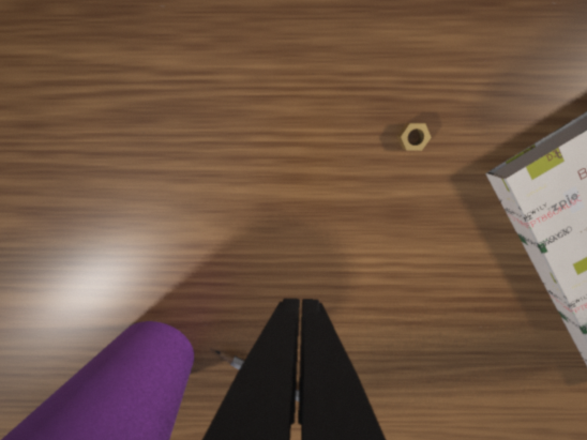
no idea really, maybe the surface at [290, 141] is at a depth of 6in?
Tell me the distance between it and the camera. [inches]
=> Maybe 7in.
